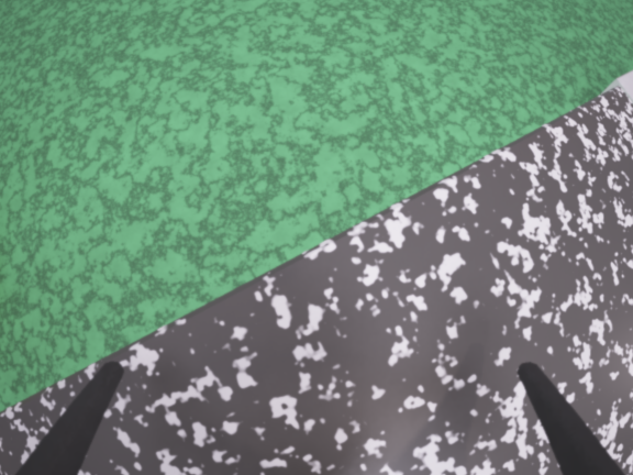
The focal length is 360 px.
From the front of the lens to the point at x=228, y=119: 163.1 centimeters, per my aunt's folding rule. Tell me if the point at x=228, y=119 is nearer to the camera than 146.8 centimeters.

no

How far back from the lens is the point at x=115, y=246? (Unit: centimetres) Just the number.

144.3

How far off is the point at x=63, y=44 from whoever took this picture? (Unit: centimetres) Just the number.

179.5

